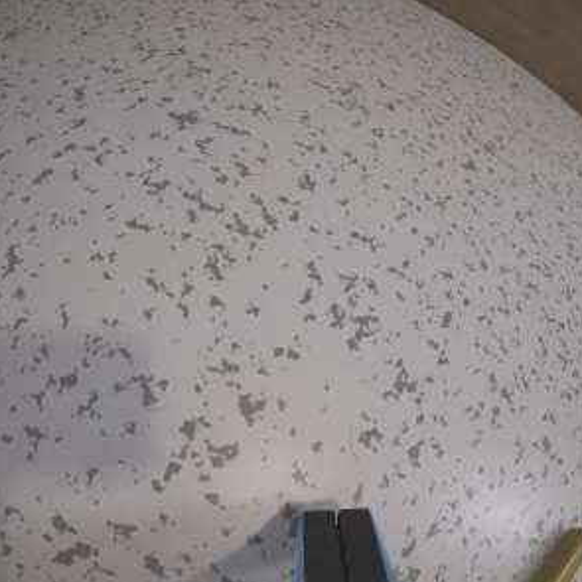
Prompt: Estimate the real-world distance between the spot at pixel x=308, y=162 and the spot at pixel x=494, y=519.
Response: Around 6.5 in, point to point.

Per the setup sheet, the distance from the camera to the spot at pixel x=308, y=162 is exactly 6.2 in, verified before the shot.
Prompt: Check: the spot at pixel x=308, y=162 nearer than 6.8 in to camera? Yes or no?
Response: yes

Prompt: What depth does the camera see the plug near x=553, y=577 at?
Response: 3.9 in from the camera.

